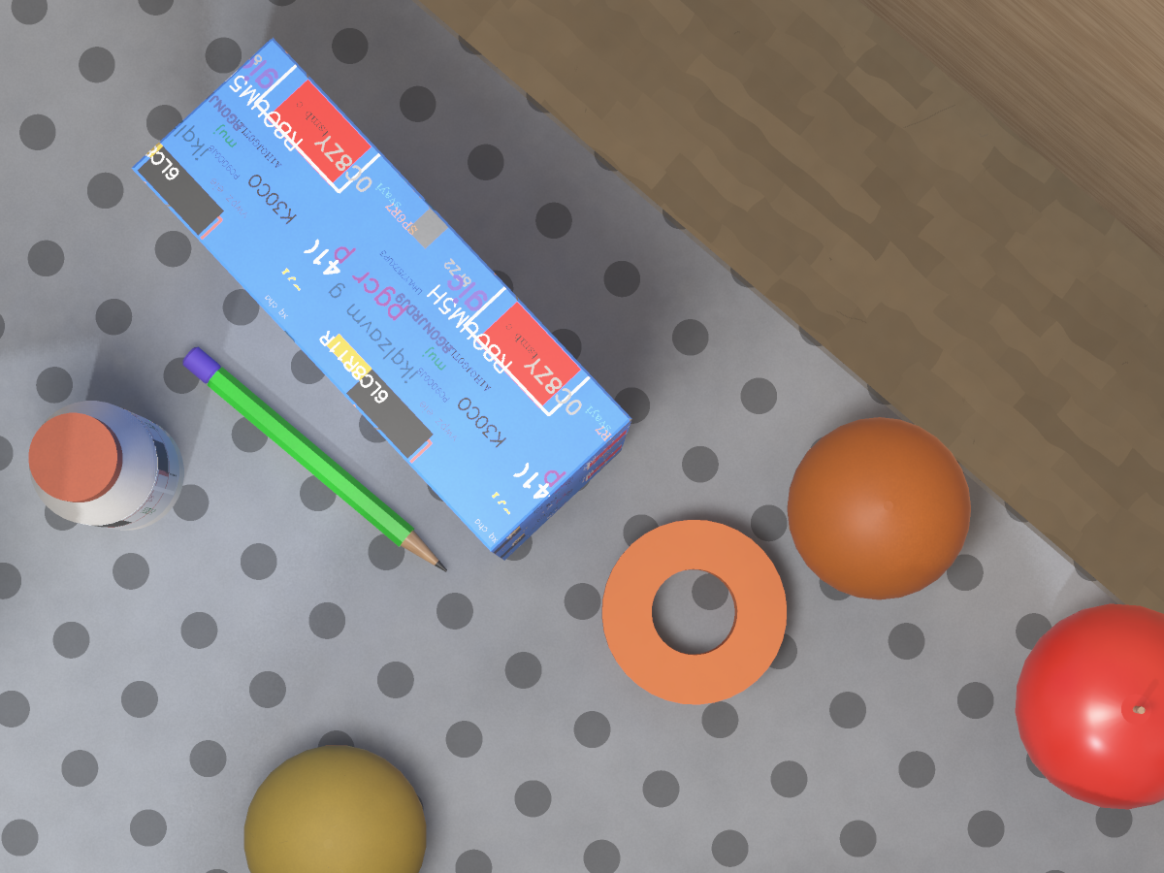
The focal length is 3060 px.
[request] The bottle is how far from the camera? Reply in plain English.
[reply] Measured from the camera, the bottle is 40.7 in away.
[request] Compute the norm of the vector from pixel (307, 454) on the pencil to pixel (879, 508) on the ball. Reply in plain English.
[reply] From pixel (307, 454) on the pencil to pixel (879, 508) on the ball it is 8.6 in.
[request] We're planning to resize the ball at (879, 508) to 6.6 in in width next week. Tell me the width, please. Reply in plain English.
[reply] The width of the ball at (879, 508) is 2.6 in.
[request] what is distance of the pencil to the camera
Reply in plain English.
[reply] The depth of the pencil is 45.3 in.
